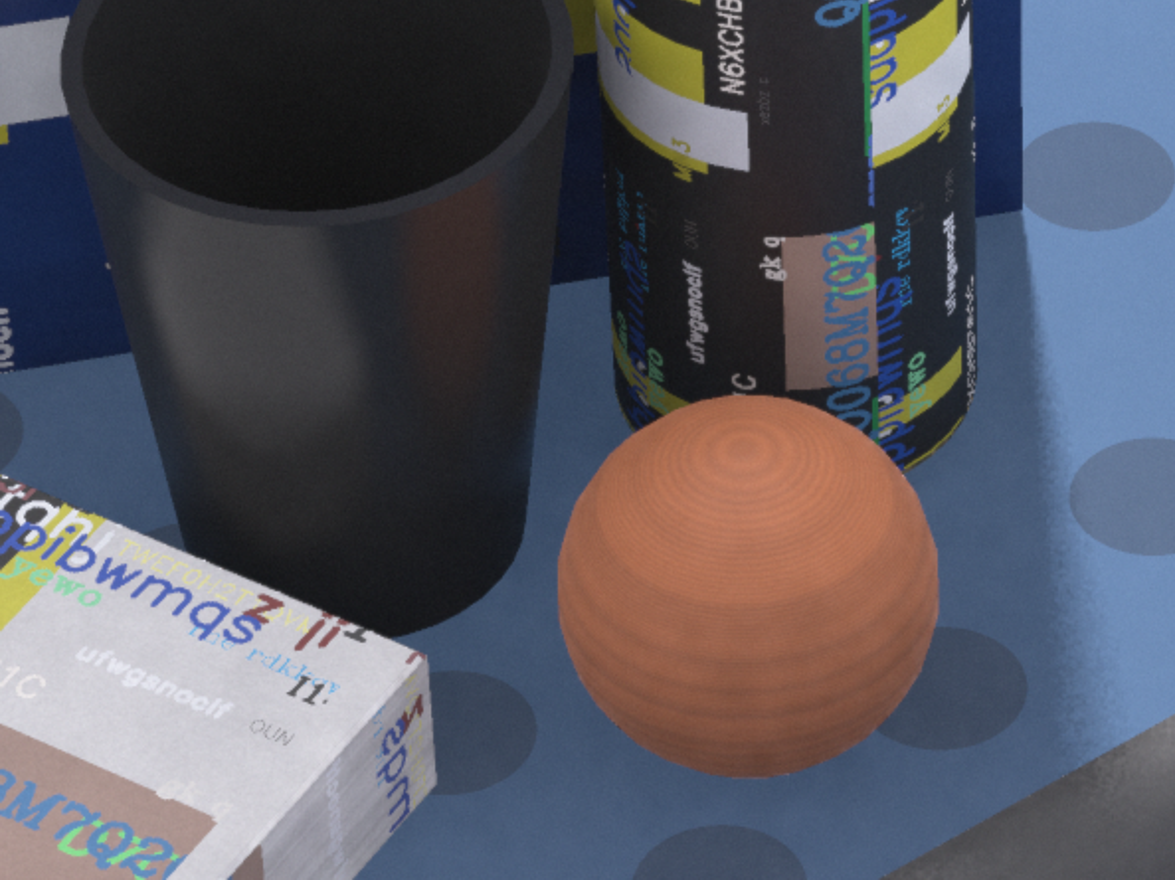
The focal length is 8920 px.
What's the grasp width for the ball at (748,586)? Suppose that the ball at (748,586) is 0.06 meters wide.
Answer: 0.06 meters
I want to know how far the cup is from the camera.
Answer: roughly 1.4 meters
